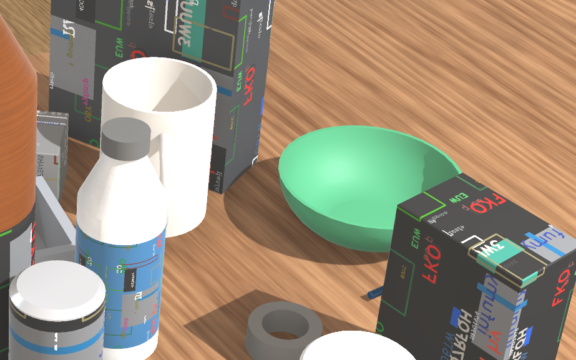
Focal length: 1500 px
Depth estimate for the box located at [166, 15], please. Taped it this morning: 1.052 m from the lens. 1.052 m, as you mentioned.
